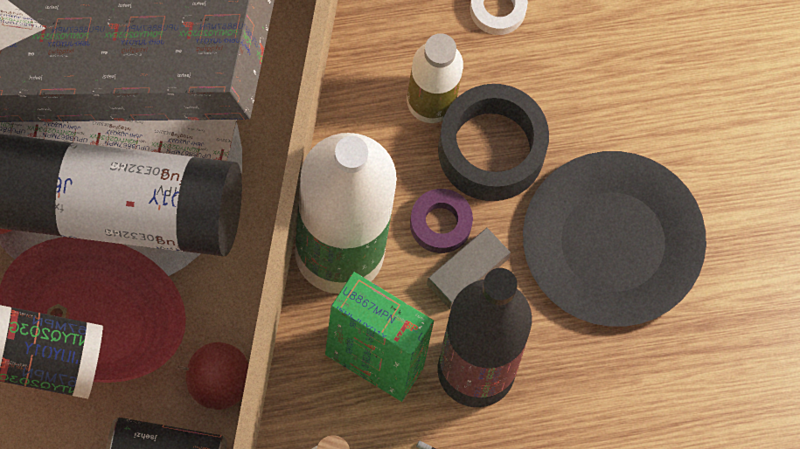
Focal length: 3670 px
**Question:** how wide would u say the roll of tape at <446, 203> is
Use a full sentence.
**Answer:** In reality, the roll of tape at <446, 203> is 0.06 metres wide.

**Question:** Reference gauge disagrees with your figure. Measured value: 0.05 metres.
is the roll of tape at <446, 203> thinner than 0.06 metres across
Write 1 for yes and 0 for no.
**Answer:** 1

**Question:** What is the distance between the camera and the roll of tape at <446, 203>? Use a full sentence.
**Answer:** The range from the camera to the roll of tape at <446, 203> is 2.96 metres.

